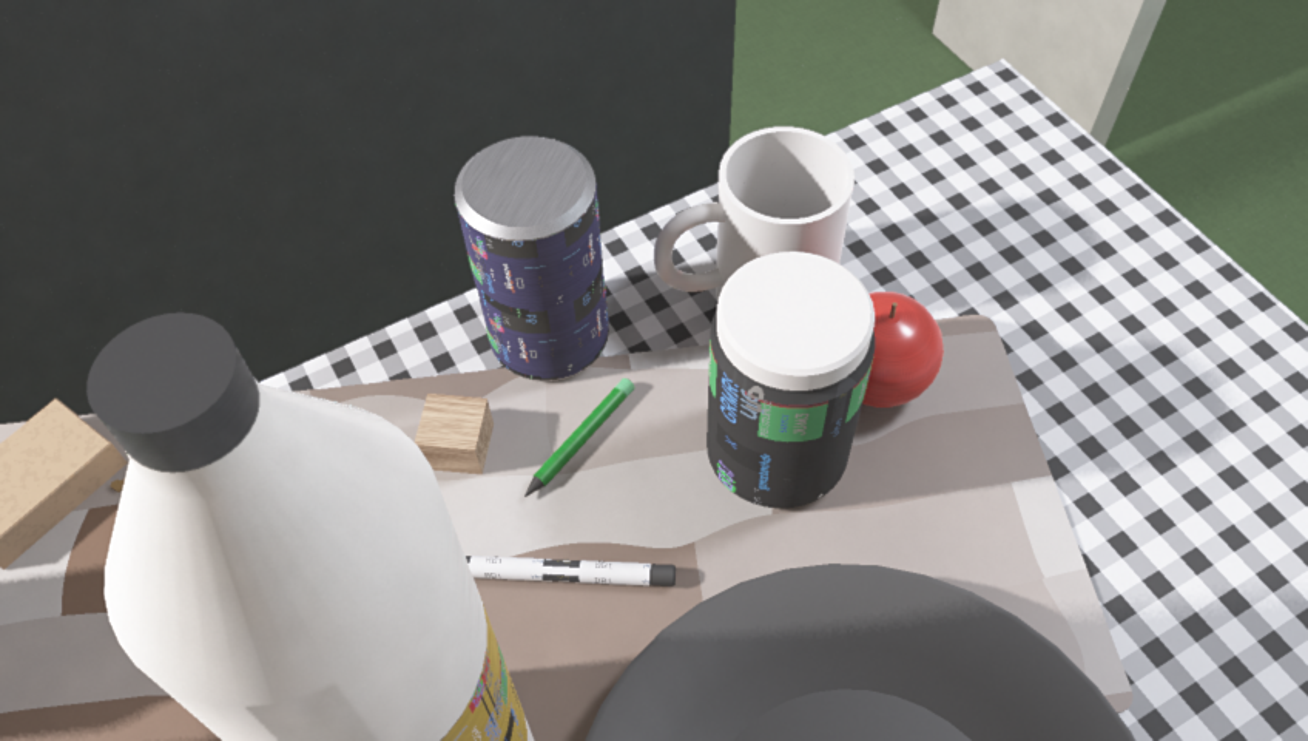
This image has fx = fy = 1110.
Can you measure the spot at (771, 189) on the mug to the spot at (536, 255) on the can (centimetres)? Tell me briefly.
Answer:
Looks like 16.1 centimetres.
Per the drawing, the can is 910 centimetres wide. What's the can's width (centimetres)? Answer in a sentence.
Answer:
I think there's been a mix-up: it looks like 6.3 centimetres, not 910 centimetres.
